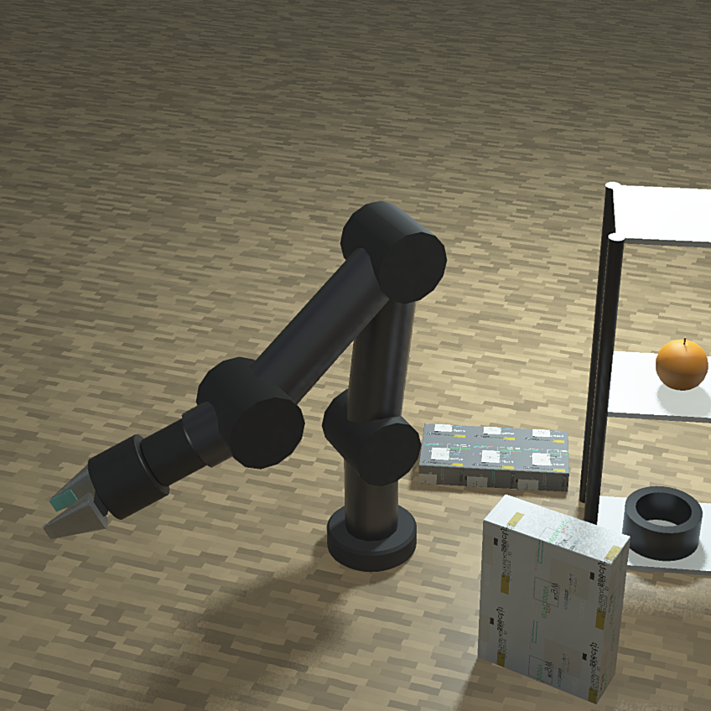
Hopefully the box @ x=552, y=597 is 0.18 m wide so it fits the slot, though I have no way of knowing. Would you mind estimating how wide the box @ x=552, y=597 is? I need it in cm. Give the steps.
Depth ≈ 159.3 cm
Opposite edges: (480, 591), (622, 607)
Apparent size = sqrt((622 - 480)^2 + (607 - 591)^2) = 143 px
Focal length ≈ 1350 px
True size = depth * apparent size / focal length = 159.3 * 143 / 1350 = 16.9 cm
